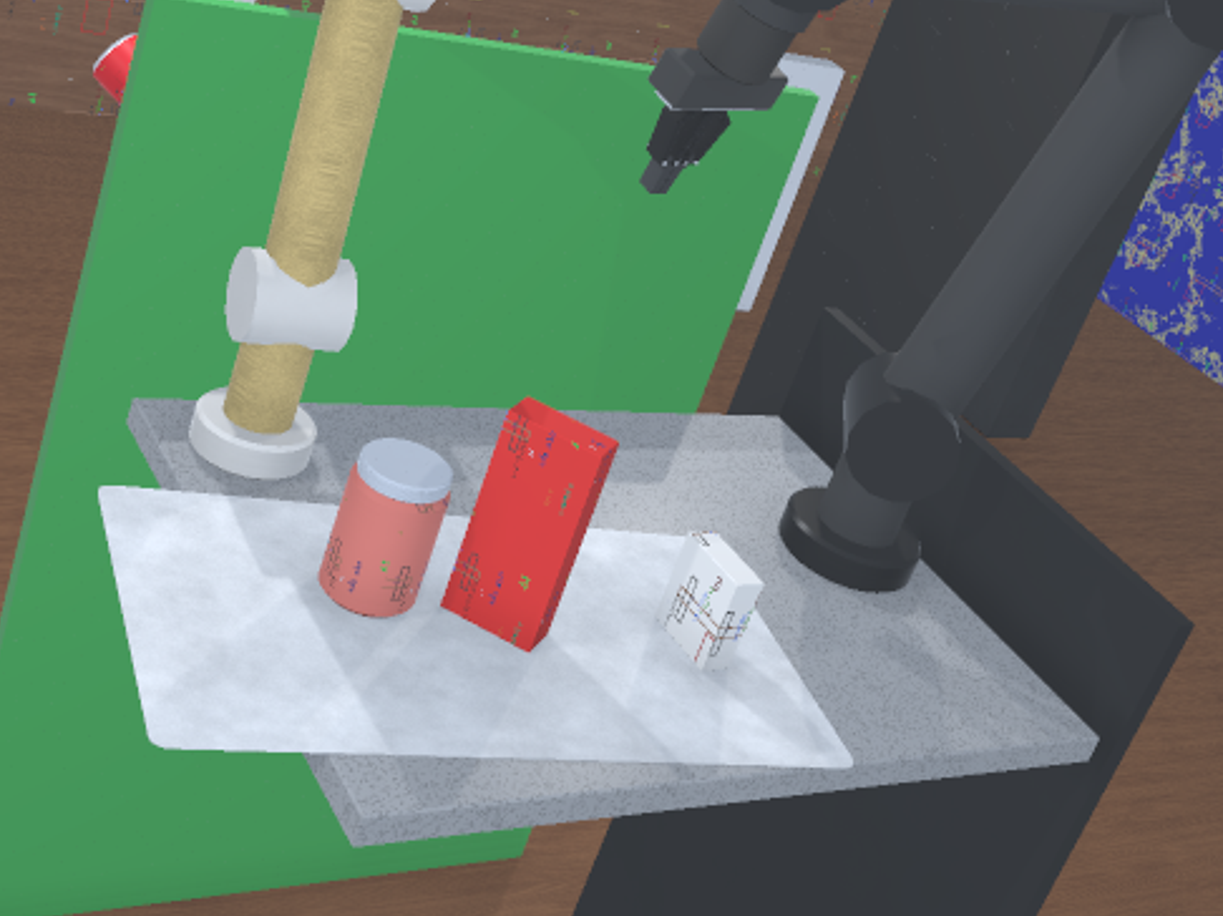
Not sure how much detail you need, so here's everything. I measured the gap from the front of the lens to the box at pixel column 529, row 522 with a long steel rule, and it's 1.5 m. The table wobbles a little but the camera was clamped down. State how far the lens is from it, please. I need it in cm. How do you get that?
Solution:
Distance = 150.0 cm (from the question)
No estimate is needed, so the answer is 150.0 cm.
